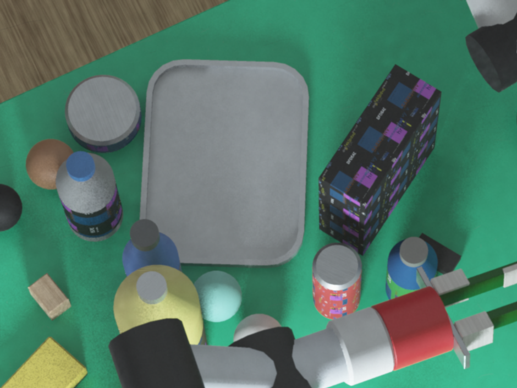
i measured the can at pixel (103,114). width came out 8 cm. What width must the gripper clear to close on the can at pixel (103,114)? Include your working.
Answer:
Actual size ≈ 8.0 cm (from the question)
Answer: 8.0 cm
